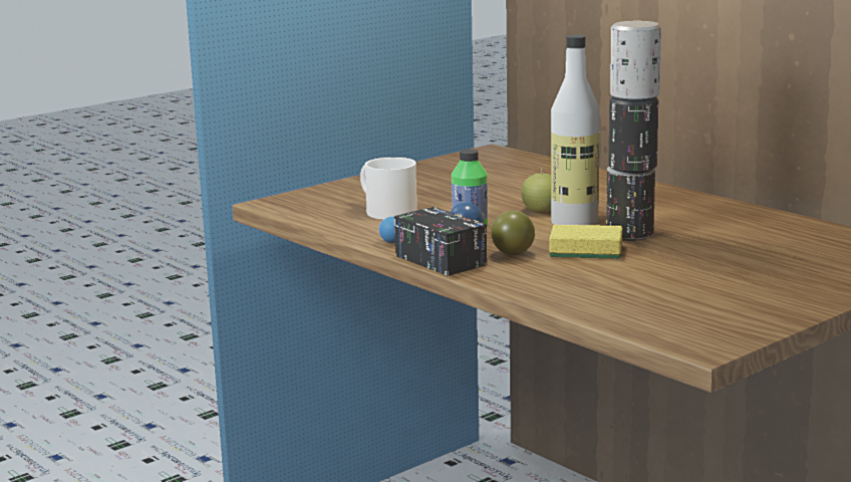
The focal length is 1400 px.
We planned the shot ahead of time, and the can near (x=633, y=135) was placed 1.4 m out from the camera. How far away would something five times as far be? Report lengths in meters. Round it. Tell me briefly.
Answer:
Going by the figure you gave, it's 7 m.
